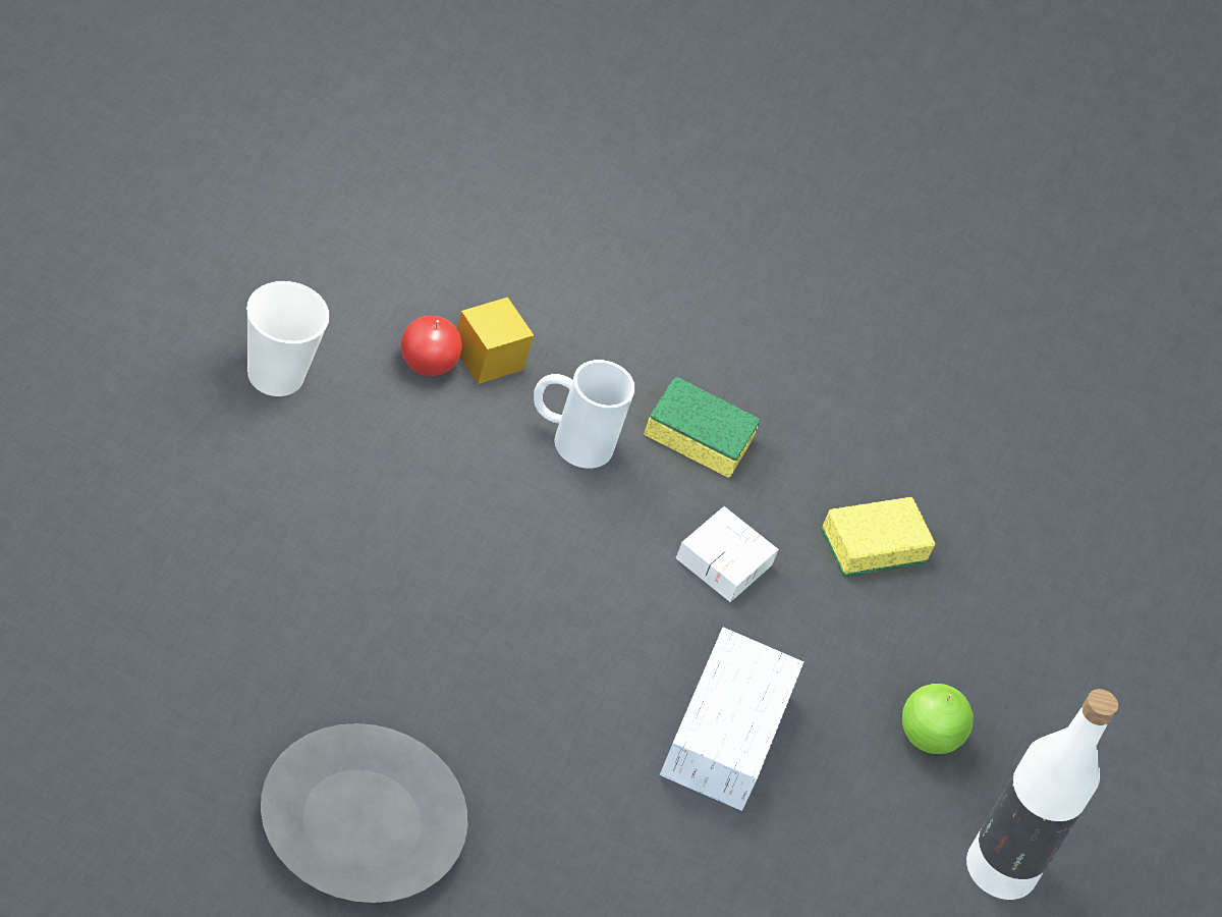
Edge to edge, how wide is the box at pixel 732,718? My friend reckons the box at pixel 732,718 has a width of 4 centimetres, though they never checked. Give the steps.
Depth ≈ 293.7 cm
Edge pixels: (690, 701), (773, 736)
Size in pixels = √((773 - 690)² + (736 - 701)²) = 90 px
Focal length ≈ 2910 px
Actual size = depth · size in pixels / focal length = 293.7 · 90 / 2910 = 9.1 cm
